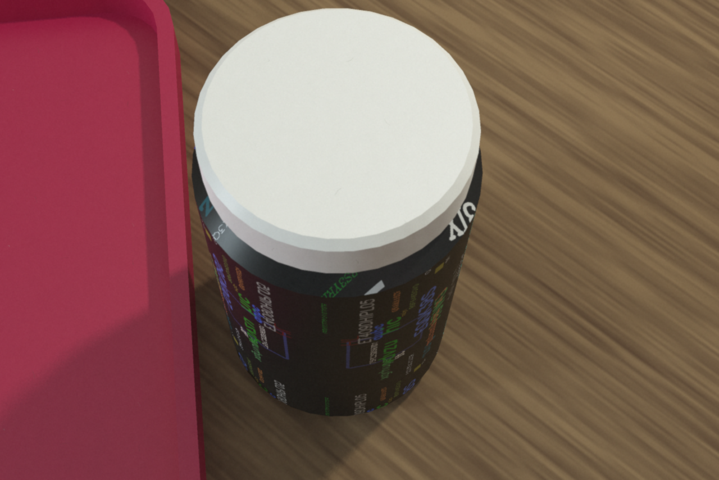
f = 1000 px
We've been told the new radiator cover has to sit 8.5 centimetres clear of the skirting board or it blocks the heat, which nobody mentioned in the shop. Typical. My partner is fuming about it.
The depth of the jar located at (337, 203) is 21.2 centimetres.
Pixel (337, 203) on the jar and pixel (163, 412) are 12.9 centimetres apart.
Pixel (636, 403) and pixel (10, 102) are 24 centimetres apart.
